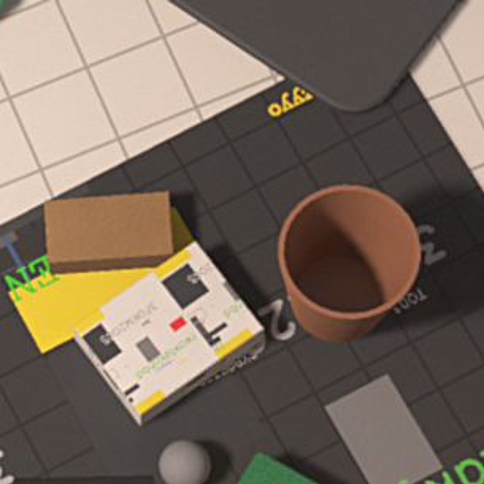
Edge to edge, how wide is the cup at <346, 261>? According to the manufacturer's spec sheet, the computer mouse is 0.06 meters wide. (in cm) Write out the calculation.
Distance ≈ 133.4 cm
Endpoints: (292, 309), (397, 203)
Apparent span = sqrt((397 - 292)^2 + (309 - 203)^2) = 149 px
Focal length ≈ 2320 px
True span = distance * apparent span / focal length = 133.4 * 149 / 2320 = 8.6 cm
